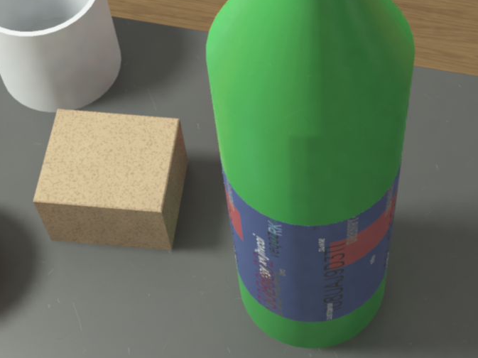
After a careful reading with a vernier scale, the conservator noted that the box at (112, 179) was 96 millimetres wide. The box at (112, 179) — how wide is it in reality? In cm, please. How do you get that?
True size = 9.6 cm (from the question)
There's nothing to calculate: the width is 9.6 cm.
